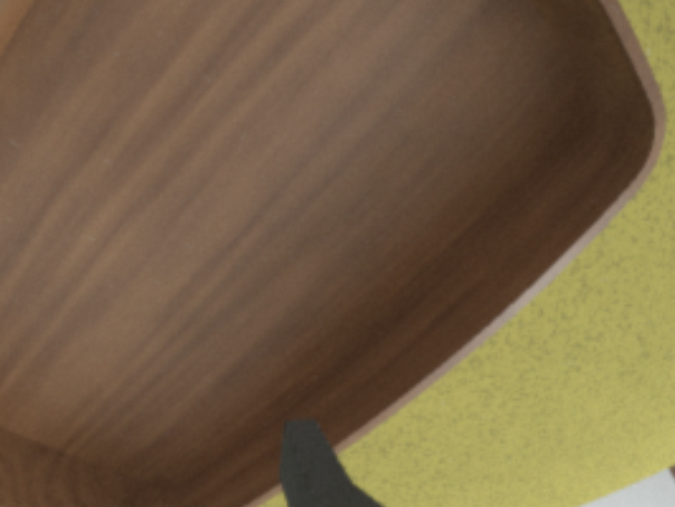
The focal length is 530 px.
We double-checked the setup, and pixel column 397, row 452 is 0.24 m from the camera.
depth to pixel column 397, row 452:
0.24 m
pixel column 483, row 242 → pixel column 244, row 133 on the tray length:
0.08 m
